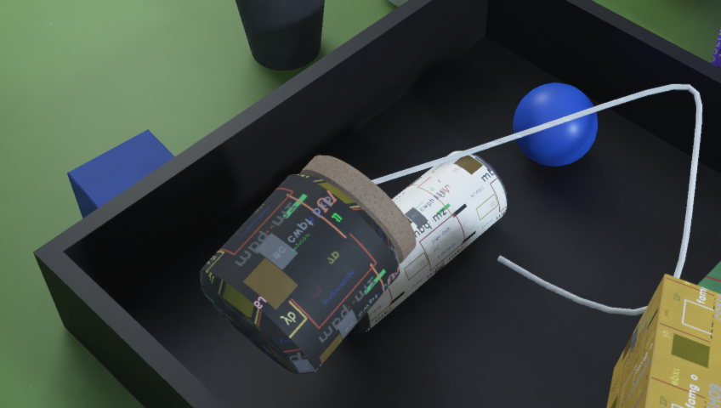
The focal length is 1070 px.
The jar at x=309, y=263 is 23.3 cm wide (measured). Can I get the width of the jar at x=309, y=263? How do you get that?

Physical size ≈ 23.3 cm, as given
No estimate is needed, so the answer is 23.3 cm.
